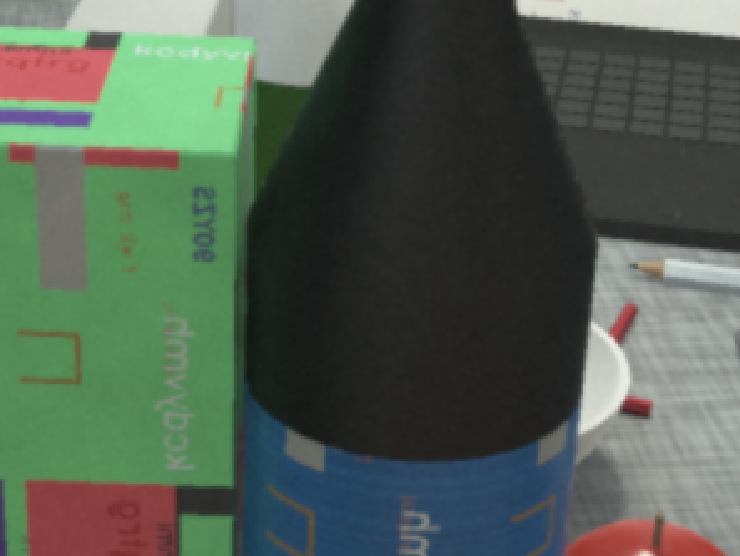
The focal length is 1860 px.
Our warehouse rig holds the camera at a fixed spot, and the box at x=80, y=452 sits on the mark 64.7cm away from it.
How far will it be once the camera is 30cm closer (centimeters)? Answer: 34.7cm
